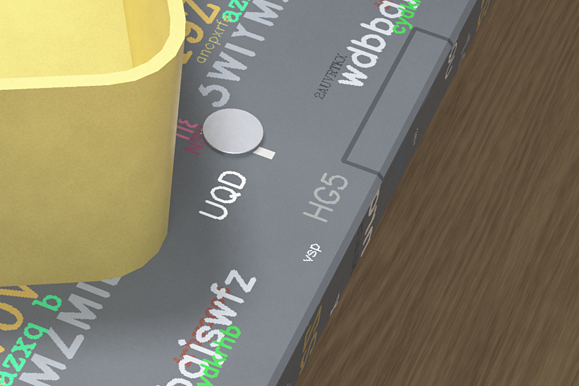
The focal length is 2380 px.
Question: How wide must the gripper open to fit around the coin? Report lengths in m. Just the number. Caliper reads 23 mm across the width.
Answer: 0.023

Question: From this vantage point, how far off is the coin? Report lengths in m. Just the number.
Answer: 0.907

